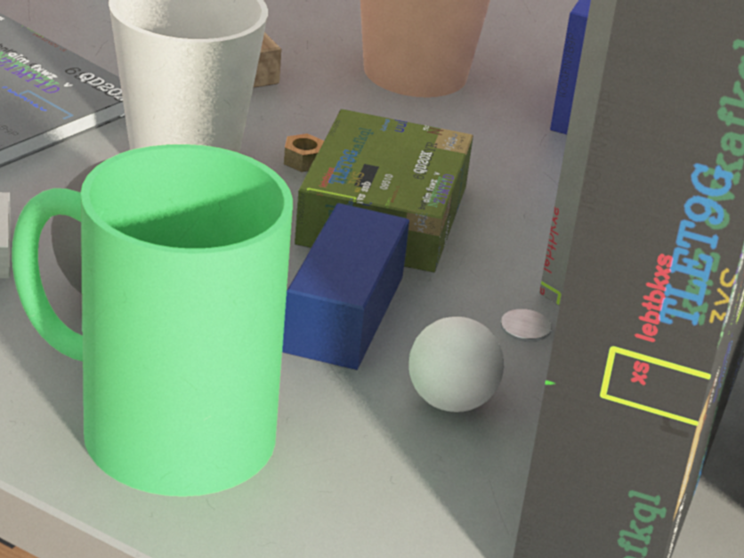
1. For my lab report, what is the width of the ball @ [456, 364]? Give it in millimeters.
39
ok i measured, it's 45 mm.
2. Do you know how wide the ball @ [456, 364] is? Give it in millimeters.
45
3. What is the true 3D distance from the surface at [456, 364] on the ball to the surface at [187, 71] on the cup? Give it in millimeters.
239
